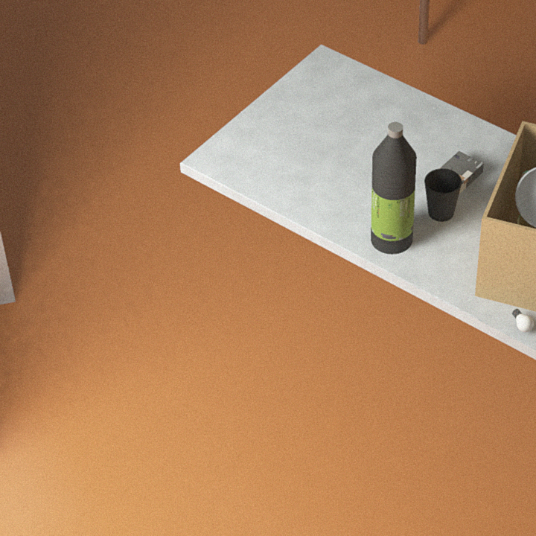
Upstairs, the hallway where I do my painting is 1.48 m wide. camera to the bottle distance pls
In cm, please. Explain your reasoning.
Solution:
True span ≈ 8.6 cm
Edge pixels: (371, 187), (414, 188)
Apparent span = √((414 − 371)² + (188 − 187)²) = 43 px
Focal length ≈ 1590 px
Distance = focal length × true span / apparent span = 1590 × 8.6 / 43 = 318.0 cm
